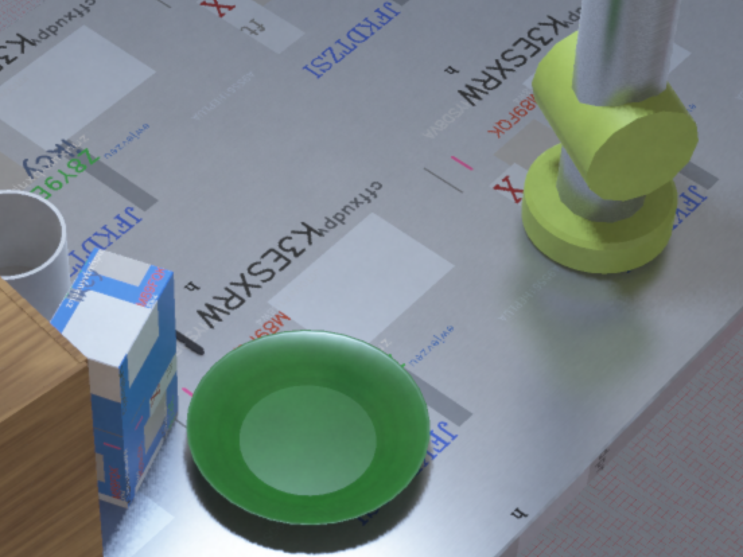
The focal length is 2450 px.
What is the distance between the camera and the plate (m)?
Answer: 1.79m
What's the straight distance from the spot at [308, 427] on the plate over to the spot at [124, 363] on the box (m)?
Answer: 0.21m
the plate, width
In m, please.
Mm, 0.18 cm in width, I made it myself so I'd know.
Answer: It looks closer to 0.18m, so I'd double-check that 0.18 cm.
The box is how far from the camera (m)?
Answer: 1.63m
